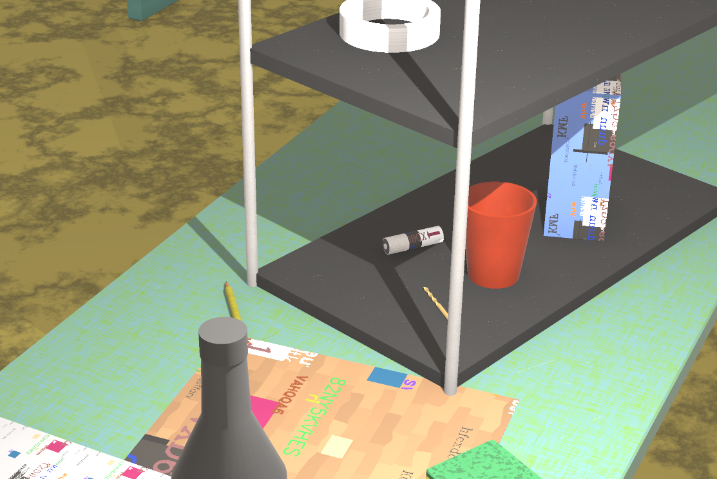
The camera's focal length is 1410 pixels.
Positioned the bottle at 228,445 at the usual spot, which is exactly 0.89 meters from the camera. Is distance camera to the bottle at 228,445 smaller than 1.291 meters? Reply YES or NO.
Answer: YES
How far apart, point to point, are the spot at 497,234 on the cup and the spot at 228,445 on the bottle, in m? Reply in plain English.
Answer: The distance from the spot at 497,234 on the cup to the spot at 228,445 on the bottle is 0.585 meters.
